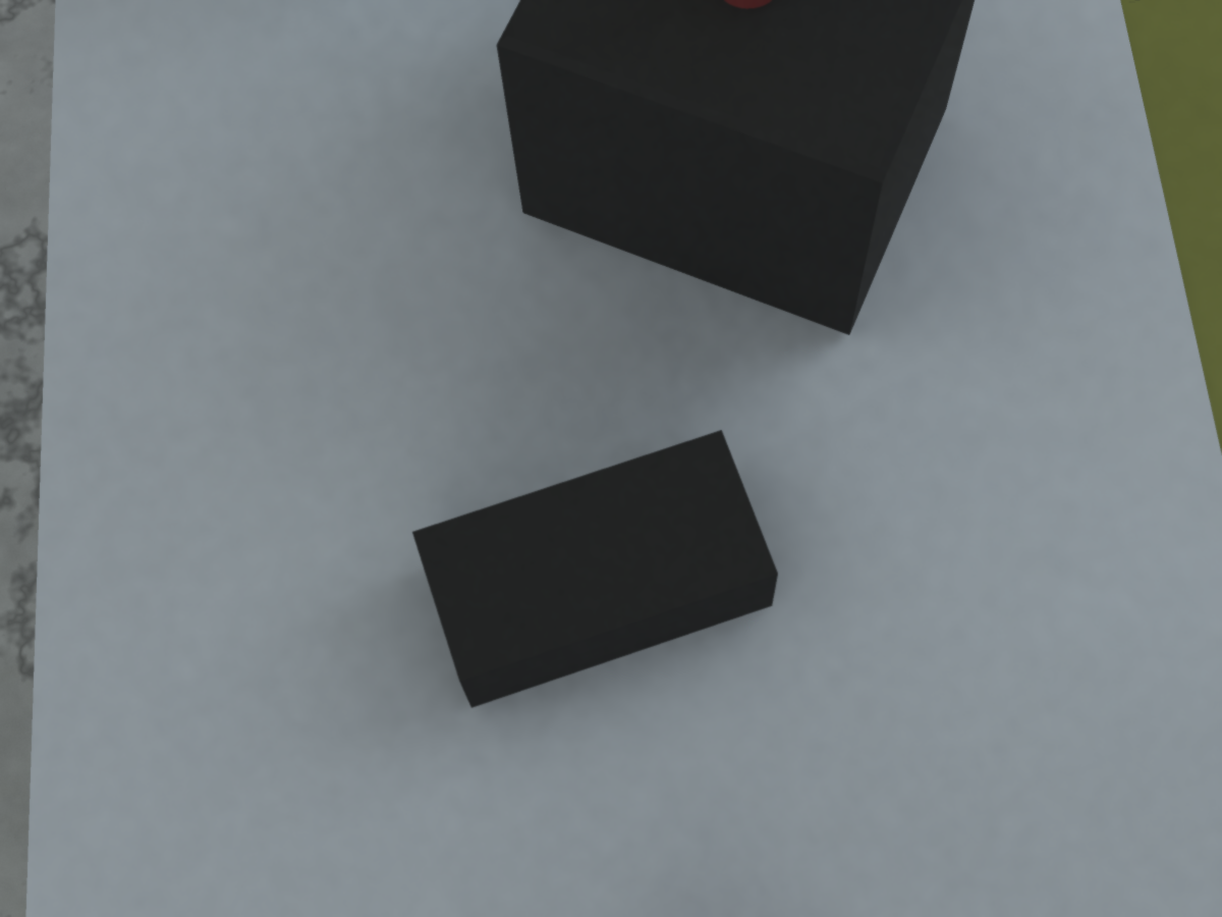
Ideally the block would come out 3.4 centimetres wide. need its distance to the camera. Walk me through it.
Real size ≈ 4.4 cm
Edges: (569, 480), (627, 654)
Apparent size = √((627 - 569)² + (654 - 480)²) = 183 px
Focal length ≈ 1800 px
Depth = focal length × real size / apparent size = 1800 × 4.4 / 183 = 43.3 cm
